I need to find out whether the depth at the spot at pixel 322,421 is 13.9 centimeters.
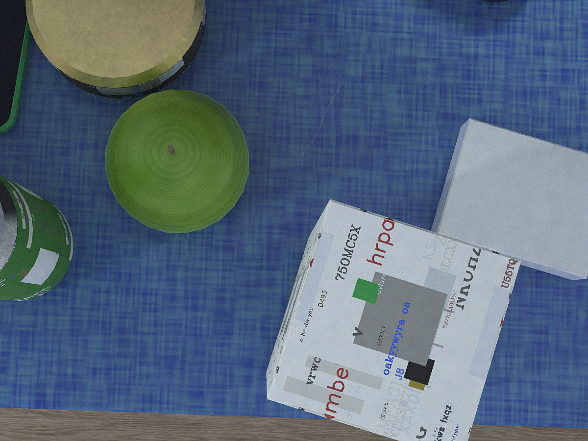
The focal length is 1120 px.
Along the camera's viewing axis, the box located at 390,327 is 37.5 centimeters out.
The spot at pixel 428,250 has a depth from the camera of 37.7 centimeters.
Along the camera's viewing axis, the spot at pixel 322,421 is 145.6 centimeters out.
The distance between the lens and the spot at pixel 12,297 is 50.8 centimeters.
